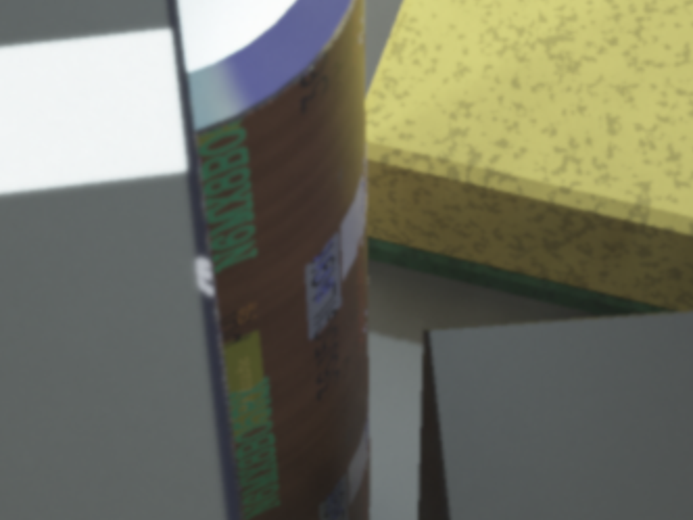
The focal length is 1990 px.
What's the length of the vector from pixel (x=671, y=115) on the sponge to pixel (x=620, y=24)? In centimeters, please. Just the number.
2.1
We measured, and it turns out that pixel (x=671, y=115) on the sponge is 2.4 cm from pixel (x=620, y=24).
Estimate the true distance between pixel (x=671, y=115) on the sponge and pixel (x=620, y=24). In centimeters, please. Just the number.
2.4
